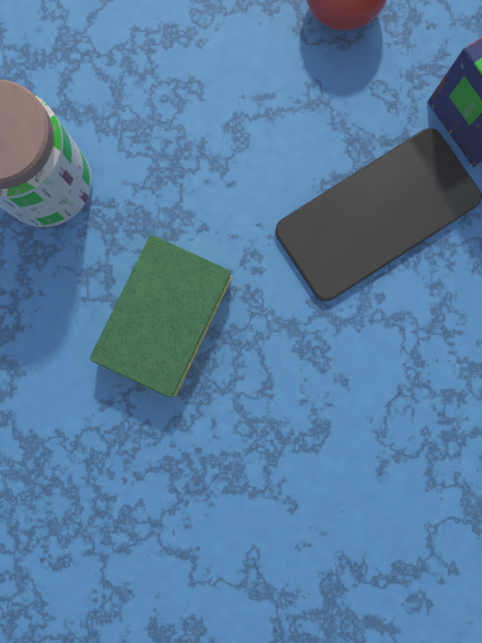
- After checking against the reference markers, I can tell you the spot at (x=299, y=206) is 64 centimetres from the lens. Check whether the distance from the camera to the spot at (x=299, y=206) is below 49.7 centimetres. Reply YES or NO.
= NO
